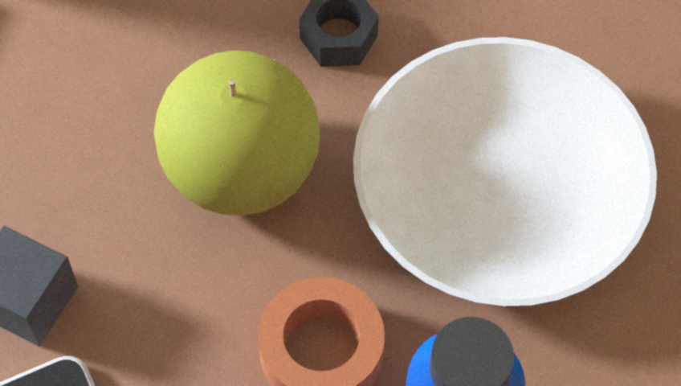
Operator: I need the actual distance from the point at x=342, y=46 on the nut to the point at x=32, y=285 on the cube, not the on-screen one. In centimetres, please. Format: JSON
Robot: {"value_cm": 18.1}
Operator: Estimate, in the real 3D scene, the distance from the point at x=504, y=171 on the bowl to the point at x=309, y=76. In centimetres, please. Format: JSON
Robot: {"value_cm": 10.2}
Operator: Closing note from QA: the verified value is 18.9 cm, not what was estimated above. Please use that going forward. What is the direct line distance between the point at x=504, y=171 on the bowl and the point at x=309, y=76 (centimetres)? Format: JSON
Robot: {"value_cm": 18.9}
